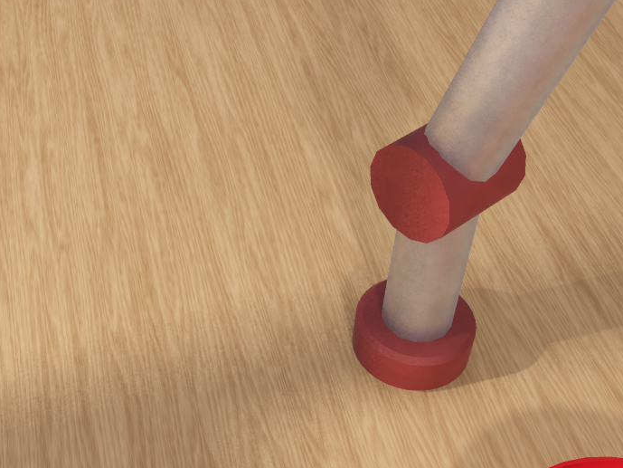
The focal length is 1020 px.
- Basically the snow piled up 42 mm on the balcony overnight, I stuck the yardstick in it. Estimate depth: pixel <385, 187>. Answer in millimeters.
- About 634 mm.
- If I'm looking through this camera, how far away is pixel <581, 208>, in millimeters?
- About 881 mm.
